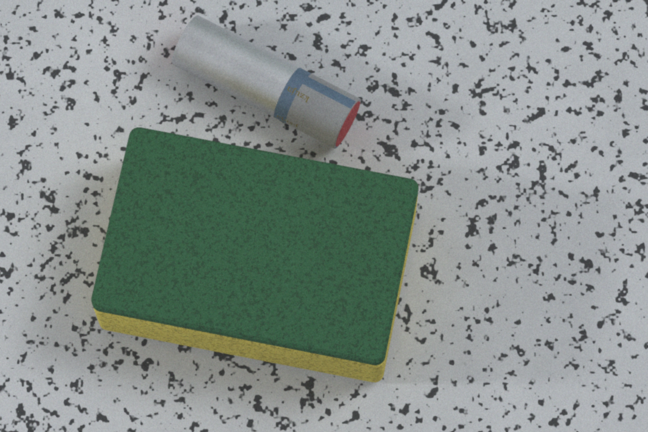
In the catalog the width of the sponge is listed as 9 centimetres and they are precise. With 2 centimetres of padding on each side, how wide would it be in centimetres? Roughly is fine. 13
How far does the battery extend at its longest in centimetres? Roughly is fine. 9
